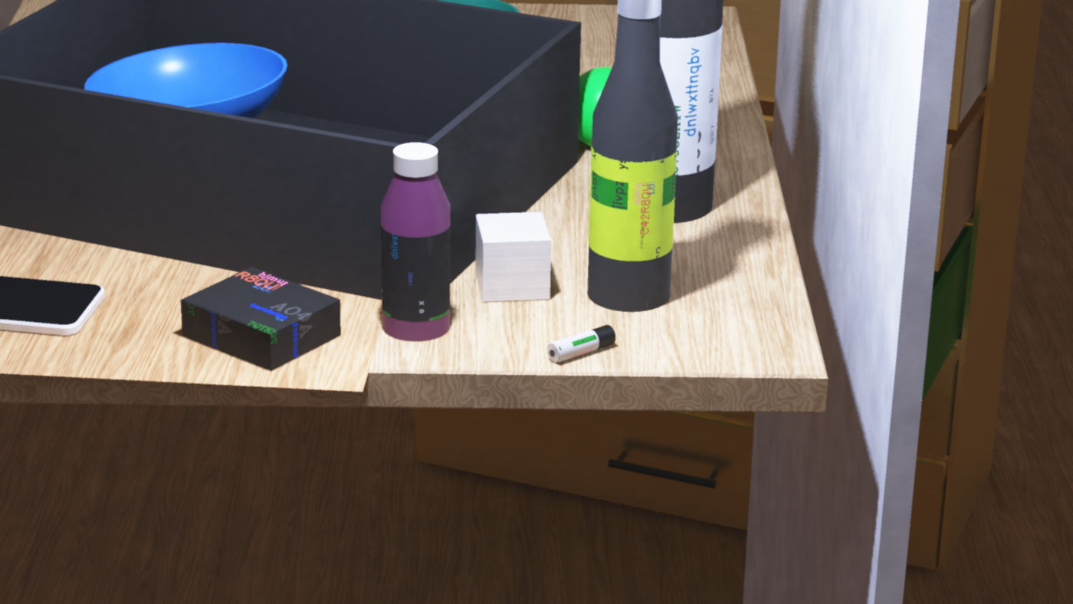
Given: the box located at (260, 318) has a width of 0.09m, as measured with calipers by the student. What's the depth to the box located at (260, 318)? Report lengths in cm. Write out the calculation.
True size = 9.0 cm (as stated)
Endpoints: (192, 293), (326, 342)
Size in the image = √((326 - 192)² + (342 - 293)²) = 143 px
Focal length ≈ 2520 px
Depth = focal length × true size / size in the image = 2520 × 9.0 / 143 = 158.6 cm
